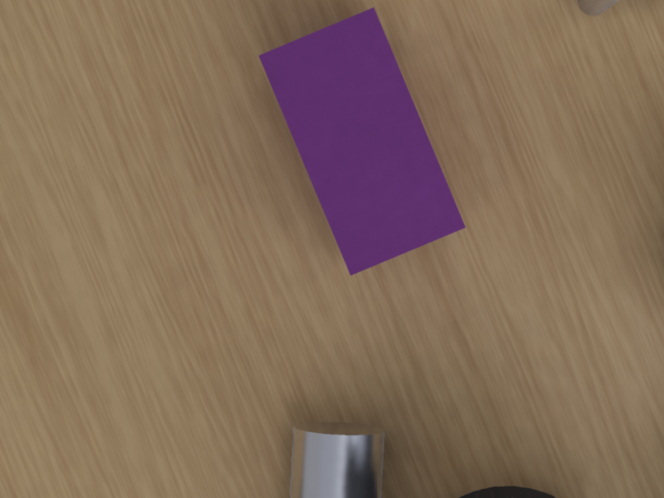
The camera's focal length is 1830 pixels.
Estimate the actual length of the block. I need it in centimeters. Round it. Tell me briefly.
7 centimetres, roughly.
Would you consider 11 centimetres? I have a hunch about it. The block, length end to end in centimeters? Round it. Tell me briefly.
7 centimetres, roughly.
